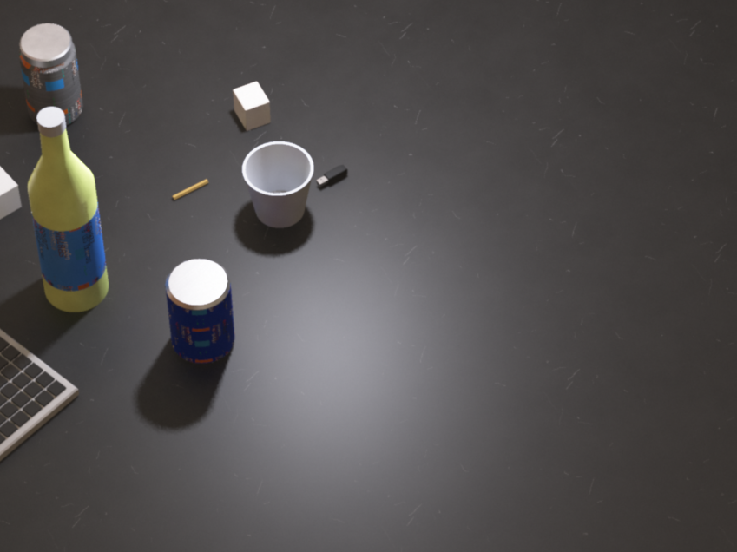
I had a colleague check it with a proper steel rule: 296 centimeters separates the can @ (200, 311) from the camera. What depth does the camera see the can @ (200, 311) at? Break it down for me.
Depth ≈ 296.0 cm (given)
So the depth is 296.0 cm.
